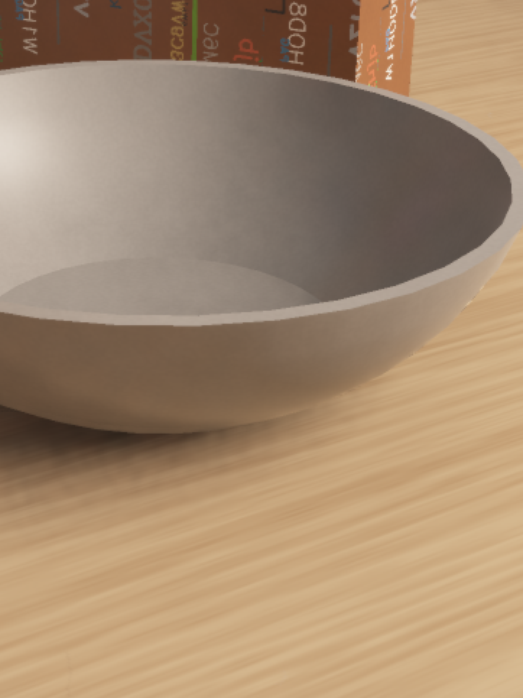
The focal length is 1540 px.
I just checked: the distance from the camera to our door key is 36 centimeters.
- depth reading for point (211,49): 35 centimeters.
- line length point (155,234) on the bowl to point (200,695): 13 centimeters.
